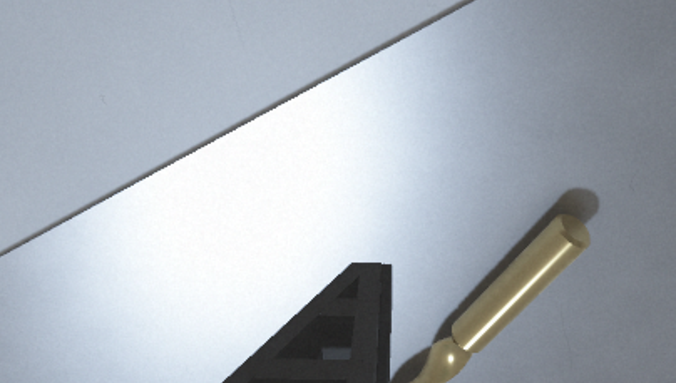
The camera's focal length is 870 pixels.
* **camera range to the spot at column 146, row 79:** 0.23 m
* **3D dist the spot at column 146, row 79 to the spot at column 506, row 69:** 0.09 m
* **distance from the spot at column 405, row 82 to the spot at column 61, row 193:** 0.1 m
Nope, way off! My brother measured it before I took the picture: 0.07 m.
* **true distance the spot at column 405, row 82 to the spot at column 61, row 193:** 0.07 m
